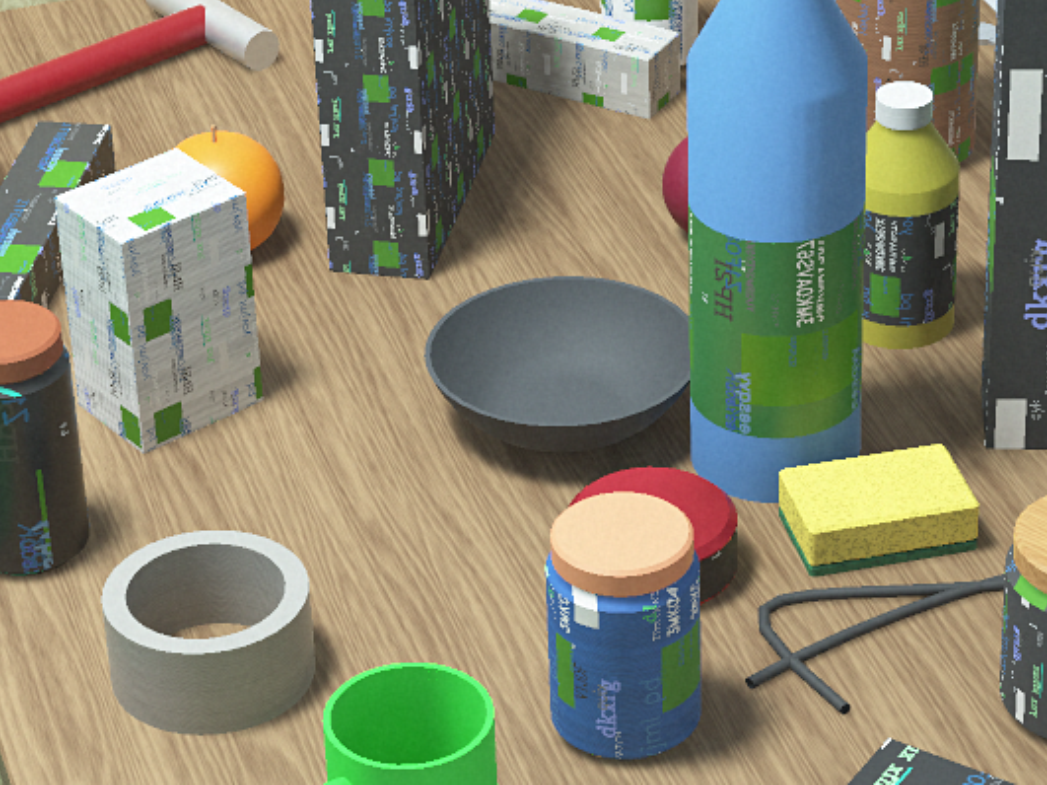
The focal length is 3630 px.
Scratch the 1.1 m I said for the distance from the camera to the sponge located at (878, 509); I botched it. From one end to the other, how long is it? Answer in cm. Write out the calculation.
Distance ≈ 180.9 cm
Edge pixels: (785, 525), (972, 494)
Size in the image = sqrt((972 - 785)^2 + (525 - 494)^2) = 190 px
Physical size = distance * size in the image / focal length = 180.9 * 190 / 3630 = 9.5 cm
